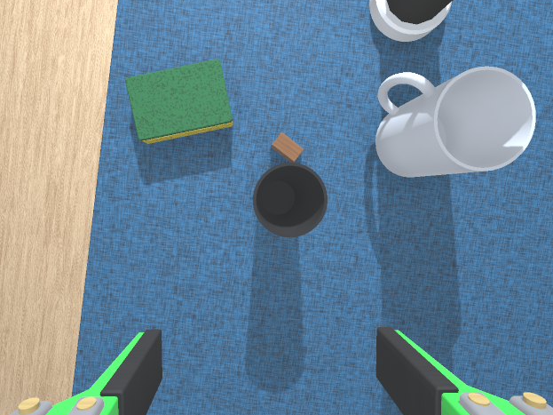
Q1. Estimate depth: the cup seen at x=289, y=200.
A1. Close to 0.373 m.

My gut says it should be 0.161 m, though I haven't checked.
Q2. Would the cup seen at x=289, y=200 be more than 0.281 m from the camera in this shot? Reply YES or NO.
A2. YES

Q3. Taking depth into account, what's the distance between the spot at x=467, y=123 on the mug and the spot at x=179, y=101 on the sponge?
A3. My estimate is 0.32 m.

